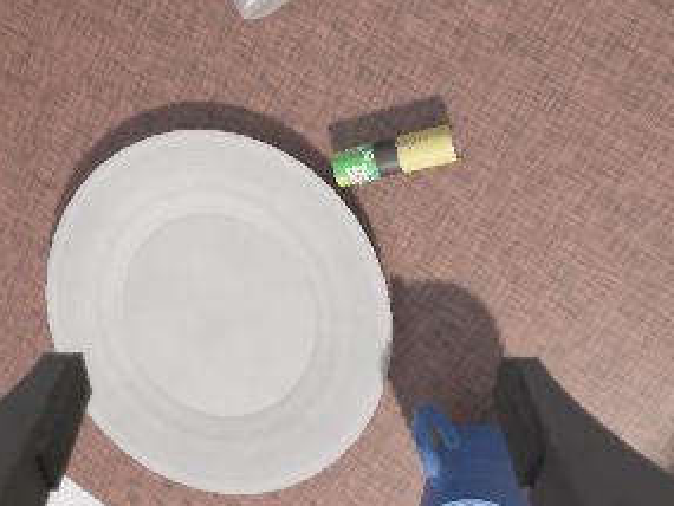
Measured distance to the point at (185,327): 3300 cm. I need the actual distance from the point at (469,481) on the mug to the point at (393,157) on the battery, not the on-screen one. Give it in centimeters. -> 18.1 cm.
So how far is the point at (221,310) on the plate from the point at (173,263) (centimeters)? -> 4.6 cm.
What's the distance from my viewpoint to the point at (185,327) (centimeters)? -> That 3300 cm doesn't fit this picture. I'd estimate 45.3 cm.
